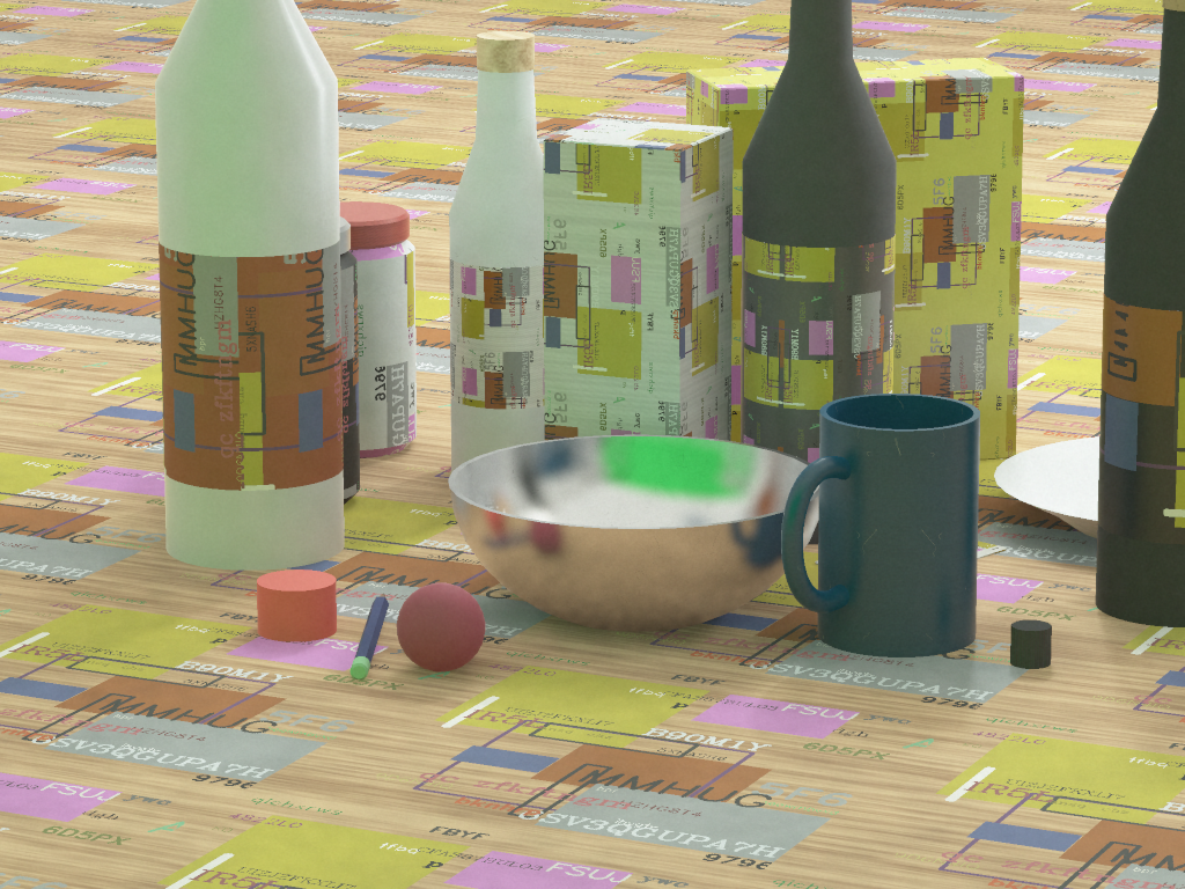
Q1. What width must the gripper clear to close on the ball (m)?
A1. I'd say 0.04 meters.

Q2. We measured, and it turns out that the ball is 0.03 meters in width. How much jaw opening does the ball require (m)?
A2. I'll go with the given 0.03 meters.

